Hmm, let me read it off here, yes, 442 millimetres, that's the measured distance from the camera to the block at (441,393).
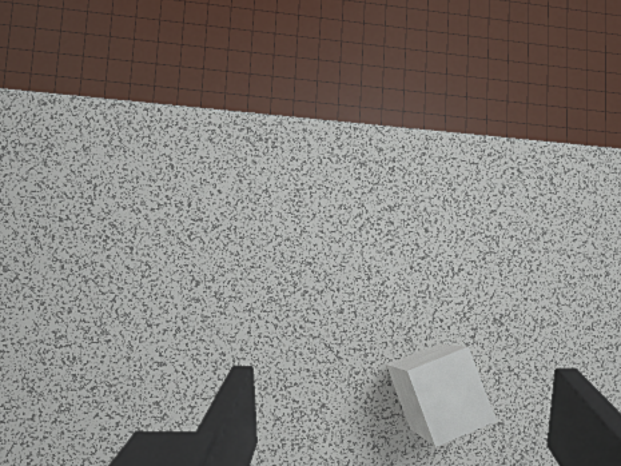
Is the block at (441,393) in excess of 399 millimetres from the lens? yep
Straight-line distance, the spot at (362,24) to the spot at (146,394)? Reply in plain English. 1610 millimetres
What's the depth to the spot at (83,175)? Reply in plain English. 536 millimetres from the camera.
